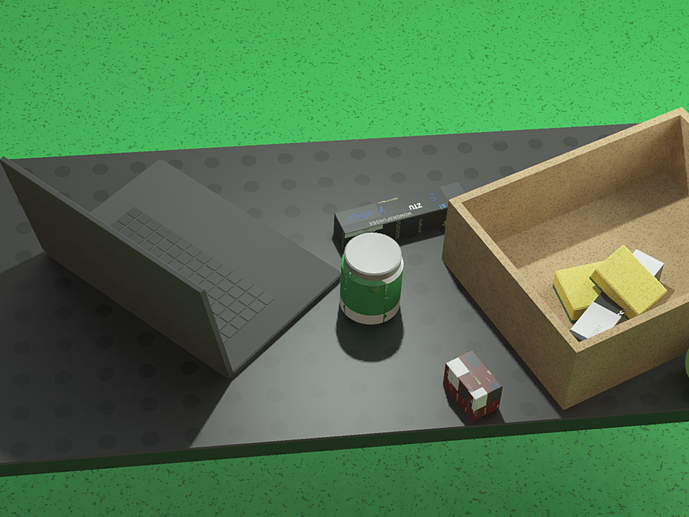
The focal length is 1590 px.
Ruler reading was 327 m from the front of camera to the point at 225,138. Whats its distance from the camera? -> It looks closer to 327cm, so I'd double-check that 327 m.
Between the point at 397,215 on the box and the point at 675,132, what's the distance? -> 43cm
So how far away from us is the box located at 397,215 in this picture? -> 224cm
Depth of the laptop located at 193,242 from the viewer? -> 223cm
